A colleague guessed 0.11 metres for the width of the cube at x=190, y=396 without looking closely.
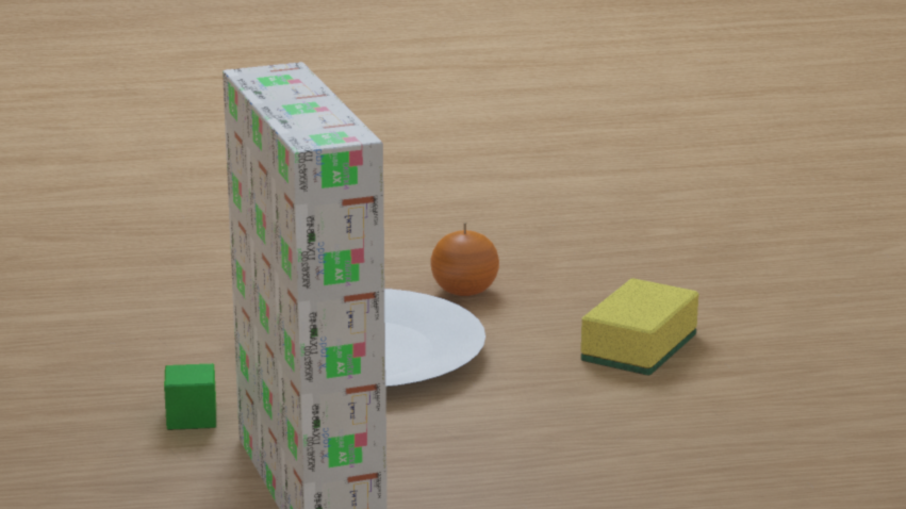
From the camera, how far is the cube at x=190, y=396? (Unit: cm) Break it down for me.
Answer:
Real size ~ 3.9 cm
Edge pixels: (165, 397), (215, 395)
Size in pixels = sqrt((215 - 165)**2 + (397 - 395)**2) = 50 px
Focal length ~ 2110 px
Depth = focal length * real size / size in pixels = 2110 * 3.9 / 50 = 164.6 cm
